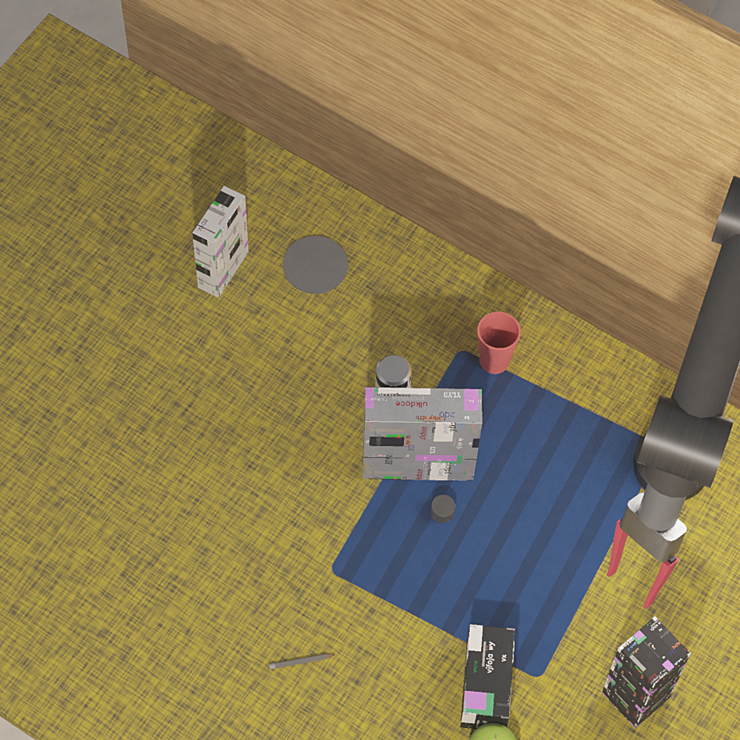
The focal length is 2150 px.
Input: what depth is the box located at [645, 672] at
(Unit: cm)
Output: 295 cm, roughly.
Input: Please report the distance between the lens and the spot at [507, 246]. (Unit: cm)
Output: Maybe 380 cm.
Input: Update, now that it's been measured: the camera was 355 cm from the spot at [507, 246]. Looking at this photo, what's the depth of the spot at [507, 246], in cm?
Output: Depth: 355 cm.
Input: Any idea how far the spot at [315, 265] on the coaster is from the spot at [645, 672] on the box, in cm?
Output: Straight line: 84 cm.
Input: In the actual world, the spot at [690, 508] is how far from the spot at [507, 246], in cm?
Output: It comes to 67 cm.
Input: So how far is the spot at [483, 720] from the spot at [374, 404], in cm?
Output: I get 45 cm.
